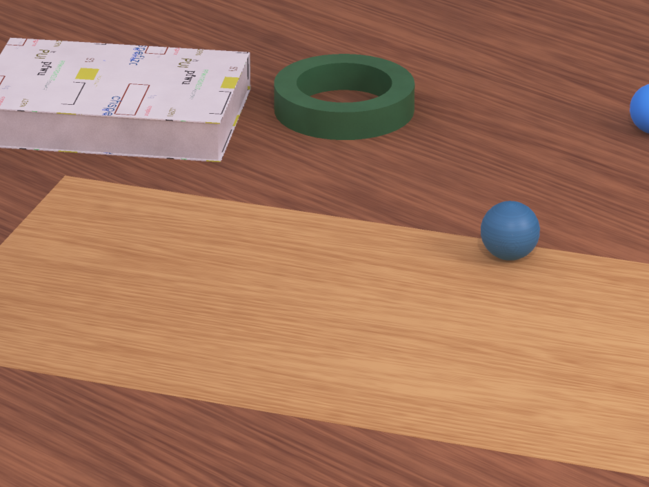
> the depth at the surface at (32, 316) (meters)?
~2.12 metres.
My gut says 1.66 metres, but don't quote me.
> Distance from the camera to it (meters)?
~2.12 metres.
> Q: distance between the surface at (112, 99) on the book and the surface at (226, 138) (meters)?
~0.09 metres.
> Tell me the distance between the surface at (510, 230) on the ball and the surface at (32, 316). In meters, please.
~0.34 metres.
